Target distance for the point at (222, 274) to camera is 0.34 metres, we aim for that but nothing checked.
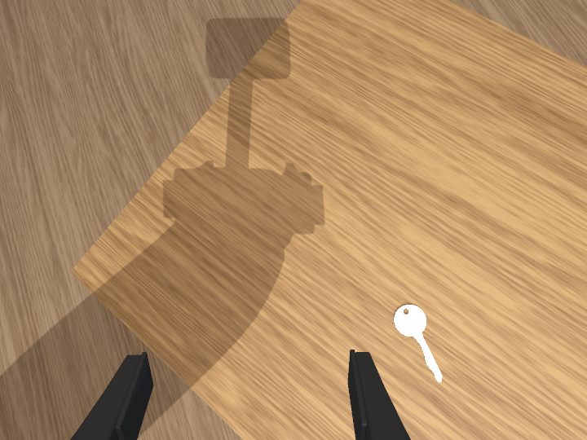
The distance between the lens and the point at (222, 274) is 0.37 metres.
